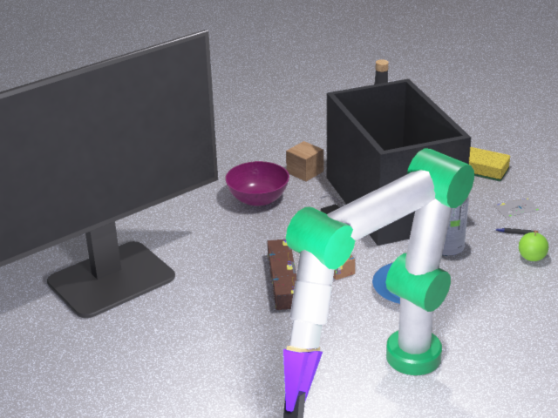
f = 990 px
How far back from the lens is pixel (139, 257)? 206 centimeters
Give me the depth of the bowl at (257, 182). 229 centimeters
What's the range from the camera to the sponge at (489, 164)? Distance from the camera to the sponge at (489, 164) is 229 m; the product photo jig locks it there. Roughly 229 centimeters. The 229 m figure must have the wrong number or unit.
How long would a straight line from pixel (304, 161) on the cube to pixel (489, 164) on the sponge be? 43 centimeters
